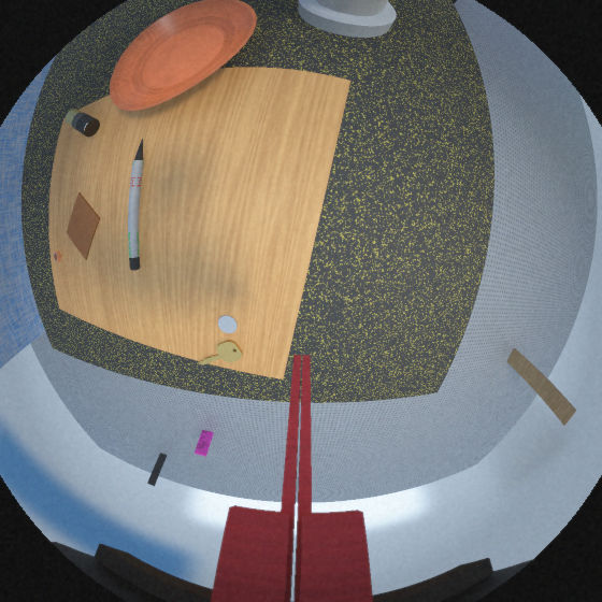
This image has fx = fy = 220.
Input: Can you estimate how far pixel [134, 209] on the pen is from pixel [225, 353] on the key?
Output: 15.7 cm
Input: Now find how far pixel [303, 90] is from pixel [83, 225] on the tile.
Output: 25.4 cm
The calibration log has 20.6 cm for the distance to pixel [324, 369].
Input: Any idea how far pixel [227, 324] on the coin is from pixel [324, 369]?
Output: 10.2 cm
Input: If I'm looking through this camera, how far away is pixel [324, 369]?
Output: 20.6 cm
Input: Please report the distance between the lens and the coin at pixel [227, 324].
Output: 18.3 cm
